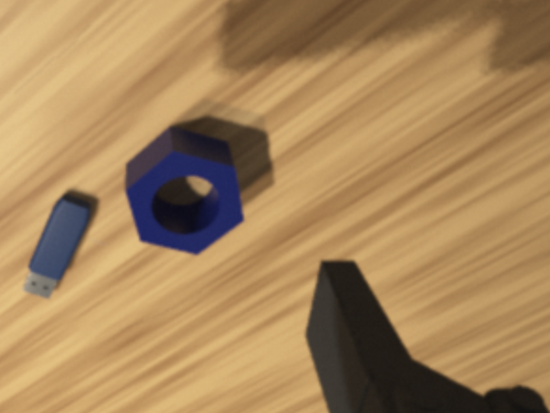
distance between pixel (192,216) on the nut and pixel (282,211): 3.8 centimeters
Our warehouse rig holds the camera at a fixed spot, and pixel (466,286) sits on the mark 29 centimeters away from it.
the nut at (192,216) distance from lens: 23.3 centimeters
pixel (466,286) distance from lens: 29 centimeters
